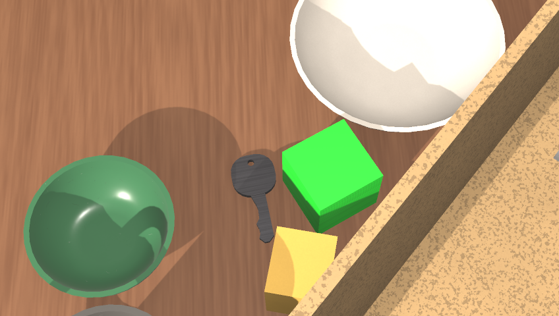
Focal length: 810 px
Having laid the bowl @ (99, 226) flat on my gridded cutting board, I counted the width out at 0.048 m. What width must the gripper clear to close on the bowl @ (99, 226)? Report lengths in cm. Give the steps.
Physical span ≈ 4.8 cm (as stated)
Answer: 4.8 cm
